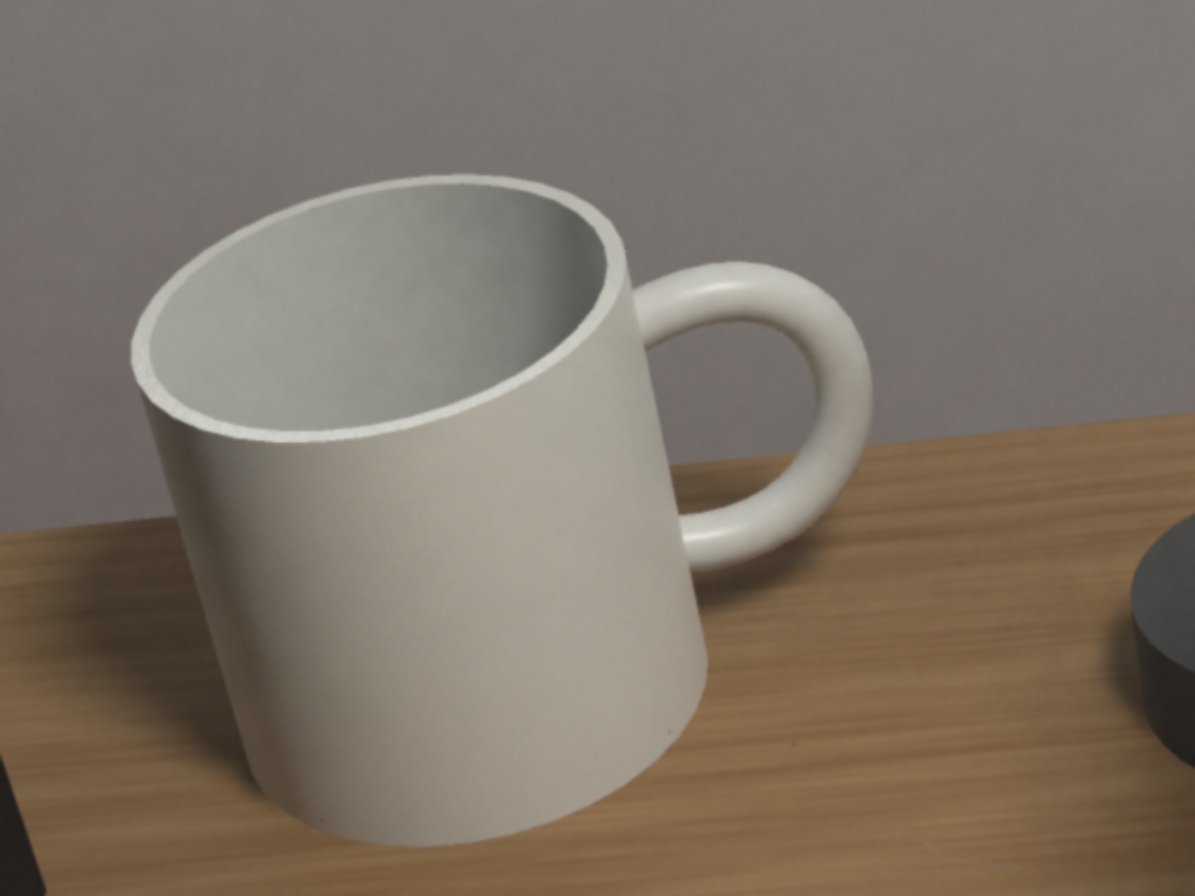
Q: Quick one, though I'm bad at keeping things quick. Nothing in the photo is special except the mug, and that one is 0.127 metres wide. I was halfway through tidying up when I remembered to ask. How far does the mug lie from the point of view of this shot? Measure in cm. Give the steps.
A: Actual size ≈ 12.7 cm (given)
Endpoints: (195, 580), (870, 382)
Apparent size = √((870 − 195)² + (580 − 382)²) = 703 px
Focal length ≈ 3710 px
Depth = focal length × actual size / apparent size = 3710 × 12.7 / 703 = 67.0 cm
